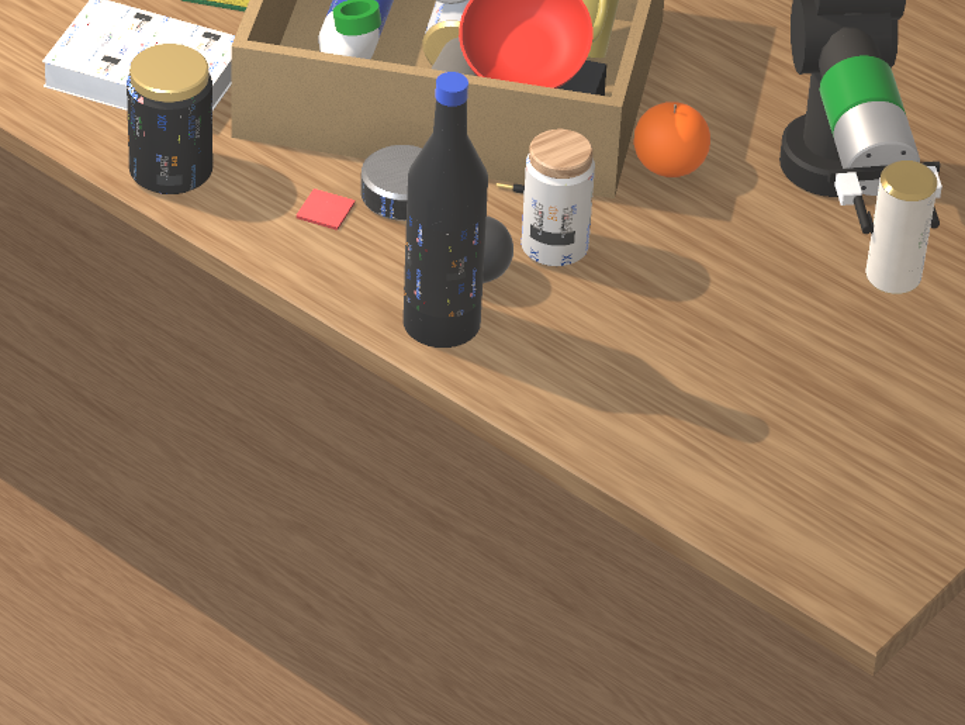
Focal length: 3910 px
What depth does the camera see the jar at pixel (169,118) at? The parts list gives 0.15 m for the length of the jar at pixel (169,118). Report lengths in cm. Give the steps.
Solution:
Actual size = 15.0 cm (your figure)
Edges: (169, 44), (169, 193)
Size in the image = 193 - 44 = 149 px
Depth = focal length * actual size / size in the image = 3910 * 15.0 / 149 = 393.6 cm
